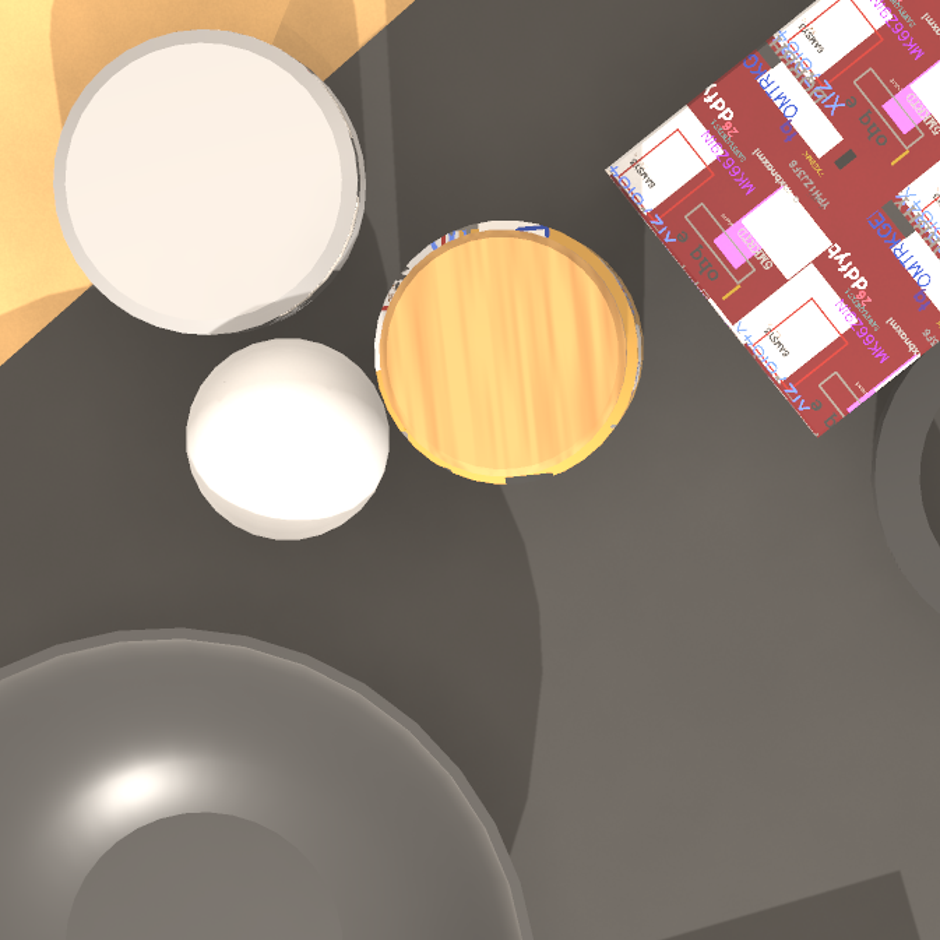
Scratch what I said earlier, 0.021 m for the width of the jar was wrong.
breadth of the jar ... 0.069 m
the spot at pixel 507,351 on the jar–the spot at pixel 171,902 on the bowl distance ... 0.226 m
